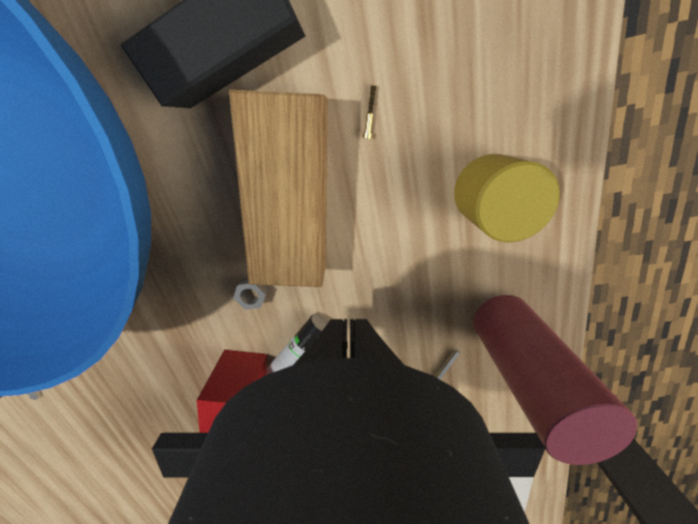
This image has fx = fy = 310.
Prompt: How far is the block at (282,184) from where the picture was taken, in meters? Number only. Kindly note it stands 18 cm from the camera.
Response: 0.18

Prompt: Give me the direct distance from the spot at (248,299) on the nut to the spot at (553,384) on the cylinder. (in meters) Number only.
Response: 0.21

